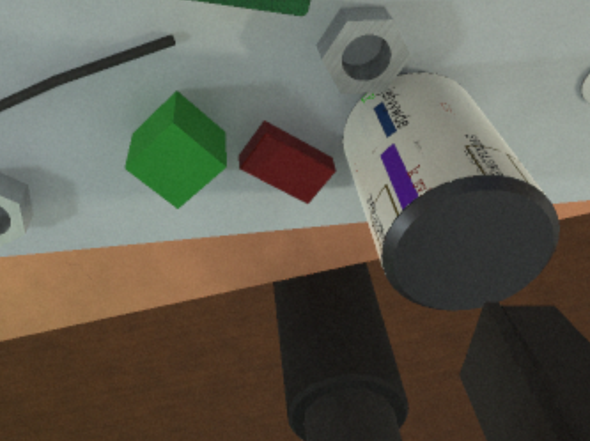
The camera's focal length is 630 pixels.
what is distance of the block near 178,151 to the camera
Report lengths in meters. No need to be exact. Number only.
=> 0.32
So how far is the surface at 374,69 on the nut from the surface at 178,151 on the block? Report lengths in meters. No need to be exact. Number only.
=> 0.11
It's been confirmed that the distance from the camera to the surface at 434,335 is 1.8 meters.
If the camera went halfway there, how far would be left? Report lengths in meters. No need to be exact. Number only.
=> 0.9
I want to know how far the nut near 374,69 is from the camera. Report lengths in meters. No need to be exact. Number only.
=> 0.32
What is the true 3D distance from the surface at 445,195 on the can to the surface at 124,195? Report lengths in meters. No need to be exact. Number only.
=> 0.19
